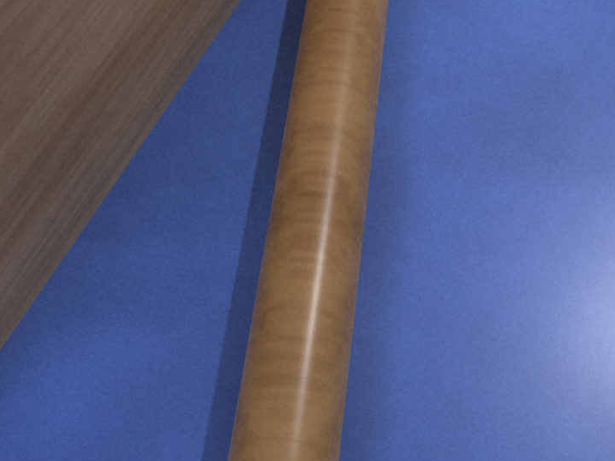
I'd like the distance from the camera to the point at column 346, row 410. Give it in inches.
10.6
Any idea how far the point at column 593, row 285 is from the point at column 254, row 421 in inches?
4.1
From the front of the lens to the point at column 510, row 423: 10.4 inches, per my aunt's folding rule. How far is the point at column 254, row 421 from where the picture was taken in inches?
9.4
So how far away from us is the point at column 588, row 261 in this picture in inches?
11.6
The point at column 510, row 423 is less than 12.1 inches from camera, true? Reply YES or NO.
YES.
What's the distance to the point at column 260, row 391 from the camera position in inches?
9.5
